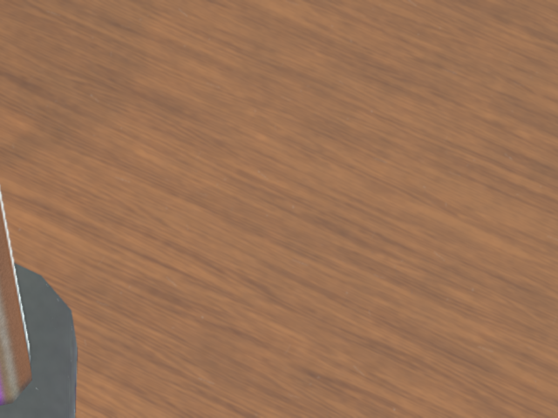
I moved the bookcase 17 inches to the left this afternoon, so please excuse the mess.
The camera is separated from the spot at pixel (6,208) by 93.6 inches.
